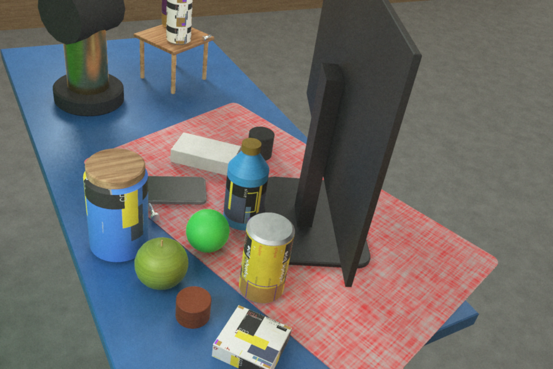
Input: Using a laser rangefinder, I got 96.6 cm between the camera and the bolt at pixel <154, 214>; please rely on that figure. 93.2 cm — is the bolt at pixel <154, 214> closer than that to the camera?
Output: No
